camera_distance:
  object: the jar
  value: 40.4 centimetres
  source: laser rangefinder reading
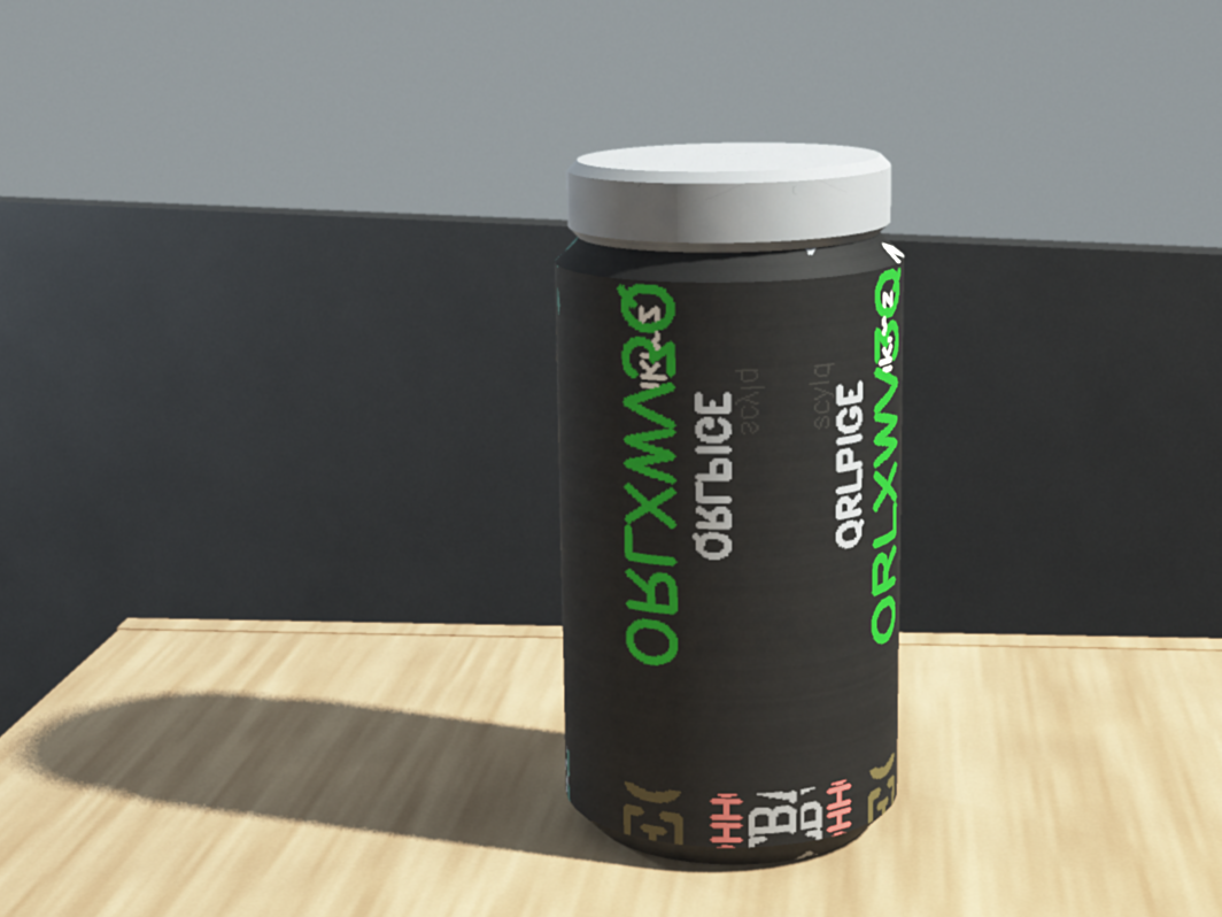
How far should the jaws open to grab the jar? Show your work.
Depth ≈ 40.4 cm (from the question)
Endpoints: (559, 503), (899, 503)
Size in the image = 899 - 559 = 340 px
Focal length ≈ 2420 px
Actual size = depth · size in the image / focal length = 40.4 · 340 / 2420 = 5.7 cm
